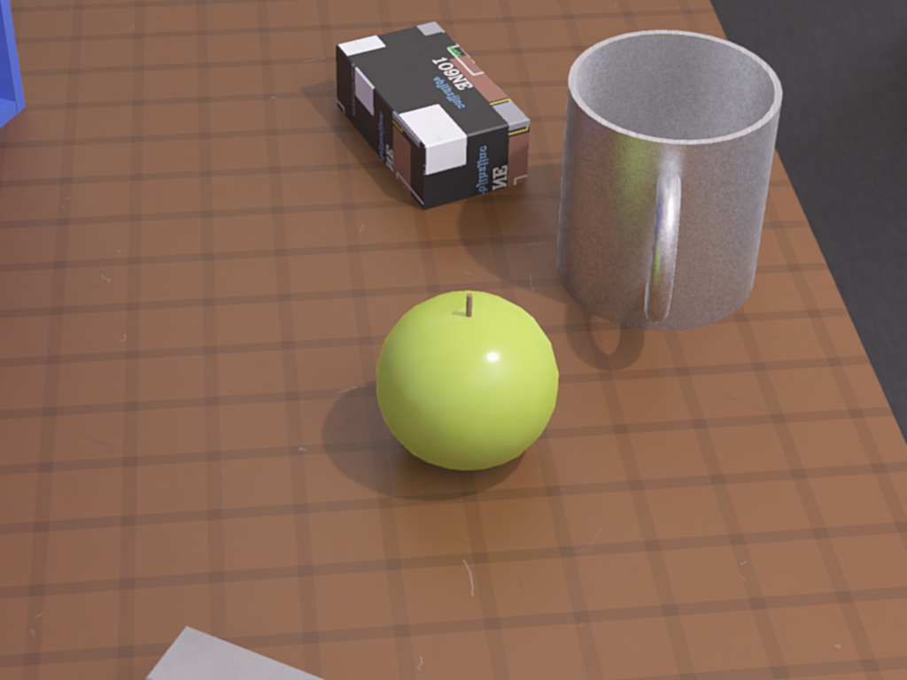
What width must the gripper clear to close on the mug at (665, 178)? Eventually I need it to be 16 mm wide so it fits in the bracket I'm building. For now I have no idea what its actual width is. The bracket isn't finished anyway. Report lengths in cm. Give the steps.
Distance ≈ 81.6 cm
Endpoints: (562, 165), (766, 195)
Apparent size = √((766 − 562)² + (195 − 165)²) = 206 px
Focal length ≈ 1870 px
Actual size = distance × apparent size ÷ focal length = 81.6 × 206 ÷ 1870 = 9.0 cm
